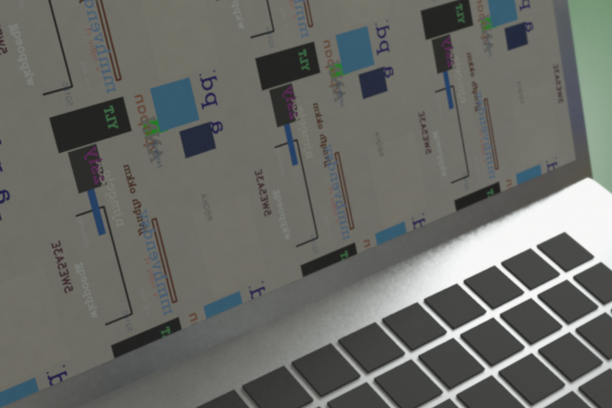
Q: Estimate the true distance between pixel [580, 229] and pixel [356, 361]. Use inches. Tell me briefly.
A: 4.7 inches or so.
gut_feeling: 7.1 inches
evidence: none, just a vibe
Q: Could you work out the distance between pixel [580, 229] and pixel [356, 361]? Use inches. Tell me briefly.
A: 4.7 inches
